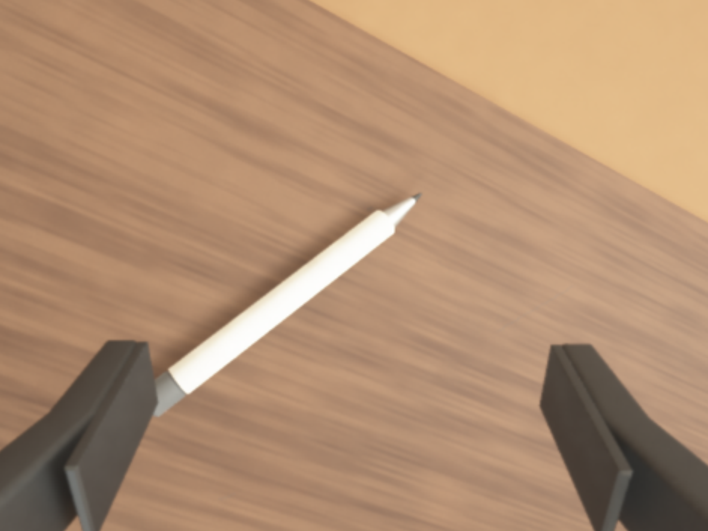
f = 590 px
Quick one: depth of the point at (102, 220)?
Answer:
195 mm
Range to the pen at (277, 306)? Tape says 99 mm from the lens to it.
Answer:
99 mm
